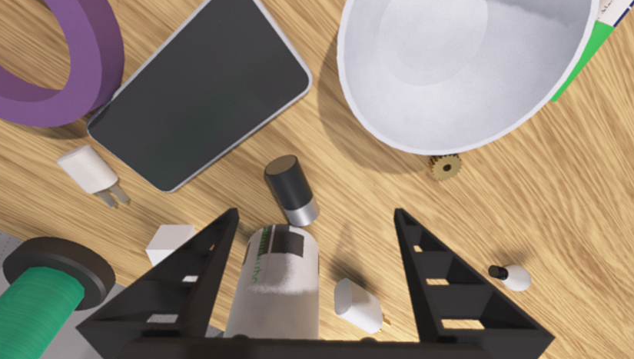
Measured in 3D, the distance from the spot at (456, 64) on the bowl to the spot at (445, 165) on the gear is 7.5cm.
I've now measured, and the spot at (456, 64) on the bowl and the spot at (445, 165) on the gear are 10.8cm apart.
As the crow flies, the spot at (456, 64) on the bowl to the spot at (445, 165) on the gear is 10.8cm.
